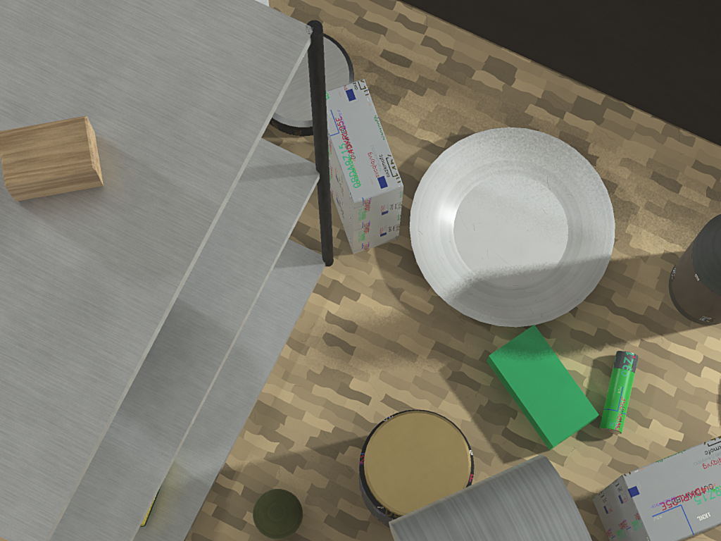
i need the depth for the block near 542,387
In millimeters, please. 1517mm
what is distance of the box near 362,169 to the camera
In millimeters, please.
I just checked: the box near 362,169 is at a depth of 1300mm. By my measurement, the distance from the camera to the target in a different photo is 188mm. 1300mm
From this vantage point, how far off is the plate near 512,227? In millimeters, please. 1449mm
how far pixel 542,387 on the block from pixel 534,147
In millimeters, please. 188mm
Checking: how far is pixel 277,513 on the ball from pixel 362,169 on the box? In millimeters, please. 262mm
